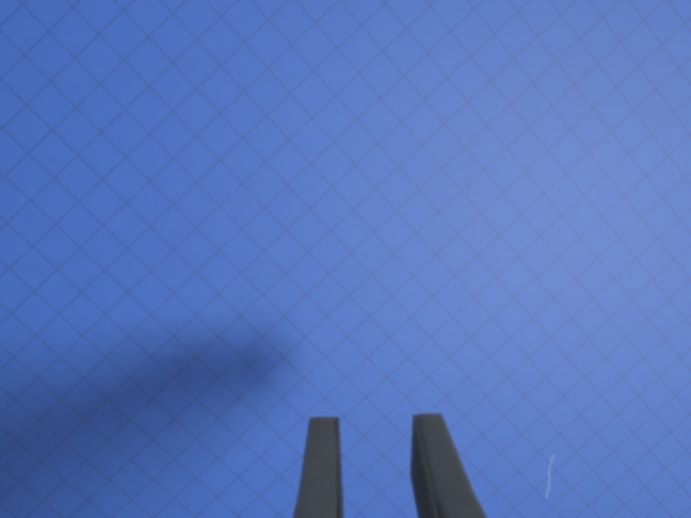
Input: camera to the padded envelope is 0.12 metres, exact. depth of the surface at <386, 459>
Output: Approx. 0.203 metres.
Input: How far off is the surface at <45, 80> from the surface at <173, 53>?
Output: Approx. 0.035 metres.
